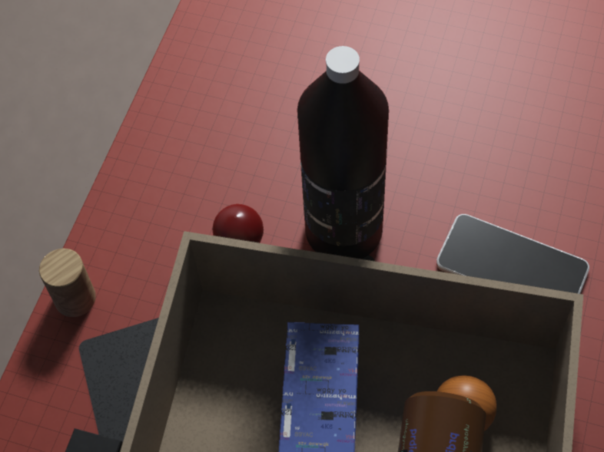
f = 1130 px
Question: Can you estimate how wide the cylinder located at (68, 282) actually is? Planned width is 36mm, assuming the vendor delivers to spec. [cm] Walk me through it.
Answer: Depth ≈ 117.1 cm
Edges: (48, 292), (86, 273)
Size in pixels = √((86 − 48)² + (292 − 273)²) = 42 px
Physical size = depth × size in pixels ÷ focal length = 117.1 × 42 ÷ 1130 = 4.4 cm
